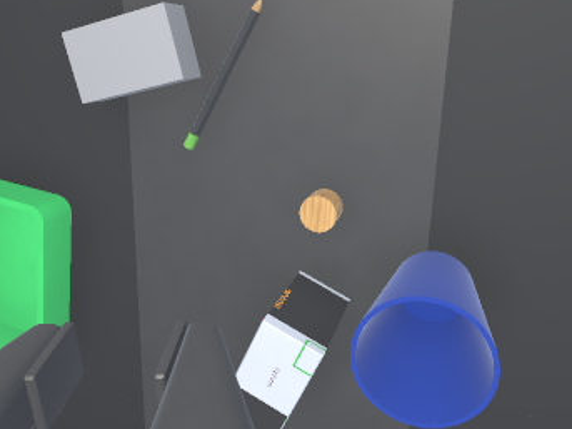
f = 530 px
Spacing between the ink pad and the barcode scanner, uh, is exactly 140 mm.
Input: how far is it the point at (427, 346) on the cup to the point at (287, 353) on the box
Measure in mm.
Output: About 98 mm.
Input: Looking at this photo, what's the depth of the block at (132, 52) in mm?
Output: About 373 mm.
